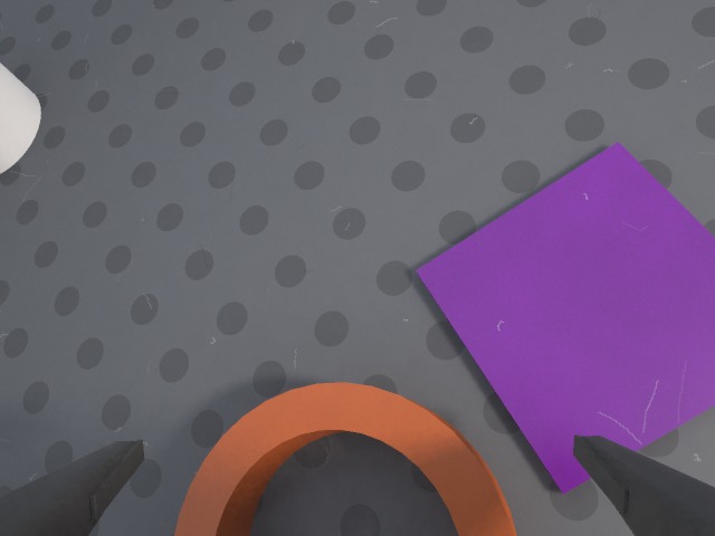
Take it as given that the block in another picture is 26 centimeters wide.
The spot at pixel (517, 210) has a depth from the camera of 18.2 centimeters.
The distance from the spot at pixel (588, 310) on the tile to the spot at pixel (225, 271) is 14 centimeters.
